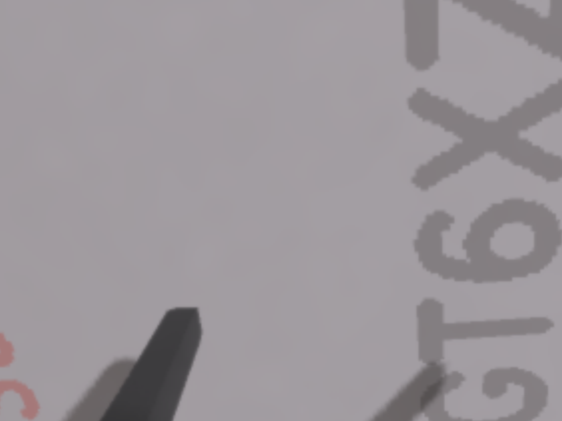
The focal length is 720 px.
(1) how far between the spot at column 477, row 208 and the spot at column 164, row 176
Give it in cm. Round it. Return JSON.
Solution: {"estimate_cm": 5}
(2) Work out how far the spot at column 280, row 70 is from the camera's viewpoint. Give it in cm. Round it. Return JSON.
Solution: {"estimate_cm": 11}
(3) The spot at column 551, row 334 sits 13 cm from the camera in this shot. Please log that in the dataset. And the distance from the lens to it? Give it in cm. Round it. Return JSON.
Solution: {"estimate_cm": 13}
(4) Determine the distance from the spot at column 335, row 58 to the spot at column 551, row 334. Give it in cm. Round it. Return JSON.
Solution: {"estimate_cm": 7}
